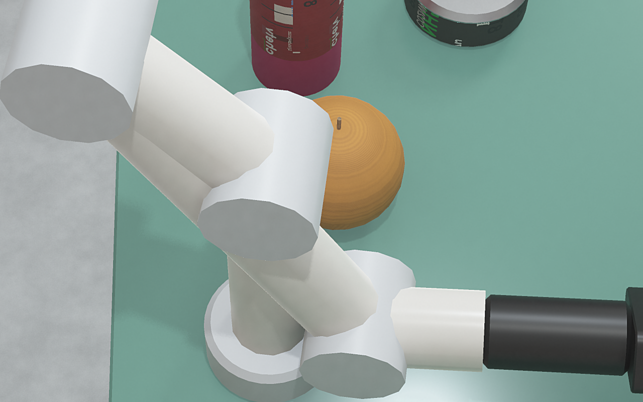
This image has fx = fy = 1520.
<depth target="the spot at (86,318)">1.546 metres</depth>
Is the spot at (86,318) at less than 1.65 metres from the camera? yes
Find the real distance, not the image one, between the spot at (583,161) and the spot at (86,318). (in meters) 0.764 metres
